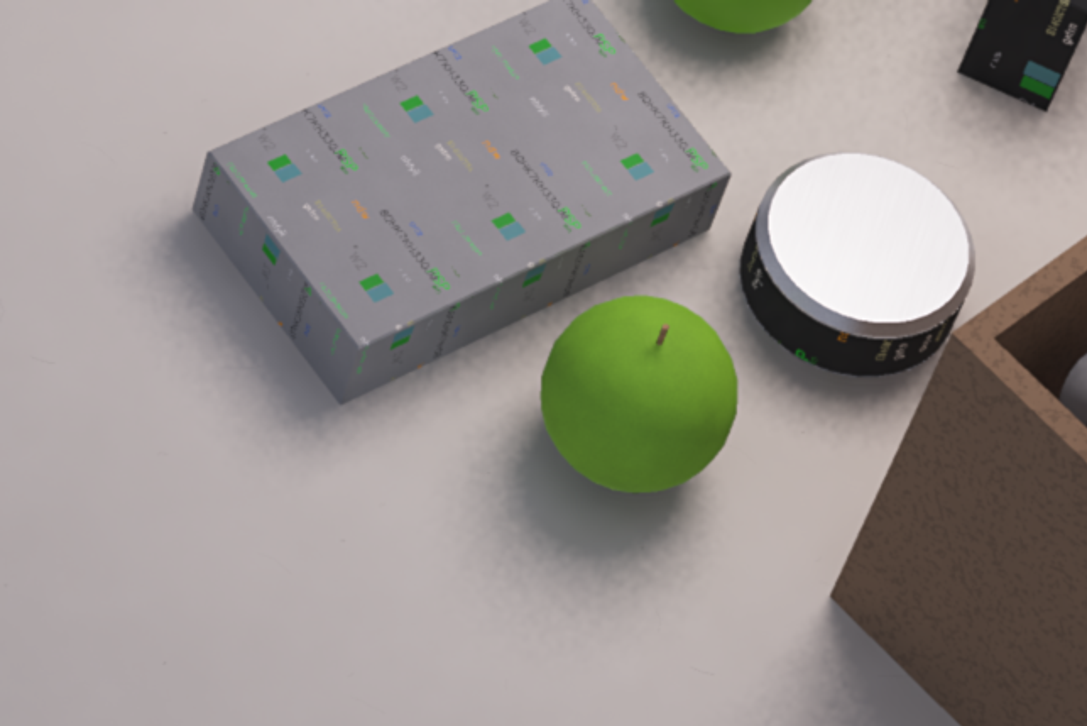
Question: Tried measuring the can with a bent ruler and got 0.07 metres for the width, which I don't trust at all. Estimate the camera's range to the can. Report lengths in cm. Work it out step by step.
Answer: Actual size ≈ 8.4 cm
Opposite edges: (755, 217), (959, 312)
Size in the image = √((959 - 755)² + (312 - 217)²) = 225 px
Focal length ≈ 5580 px
Distance = focal length × actual size / size in the image = 5580 × 8.4 / 225 = 208.3 cm
